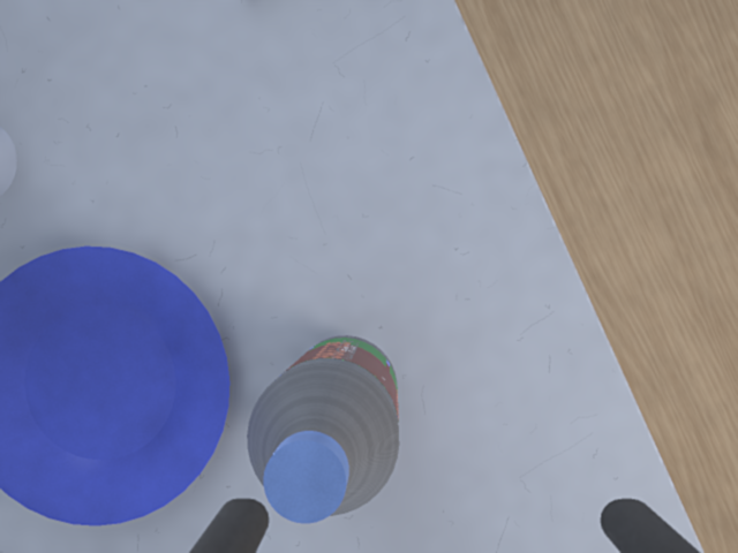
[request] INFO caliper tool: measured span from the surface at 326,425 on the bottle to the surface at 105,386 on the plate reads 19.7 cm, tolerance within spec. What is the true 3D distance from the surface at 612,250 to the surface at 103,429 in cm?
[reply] approximately 75.5cm
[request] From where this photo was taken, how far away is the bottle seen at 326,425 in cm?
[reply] approximately 20.6cm
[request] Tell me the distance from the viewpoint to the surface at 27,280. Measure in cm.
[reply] approximately 33.8cm
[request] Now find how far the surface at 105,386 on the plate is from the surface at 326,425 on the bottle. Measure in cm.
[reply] 19.7cm
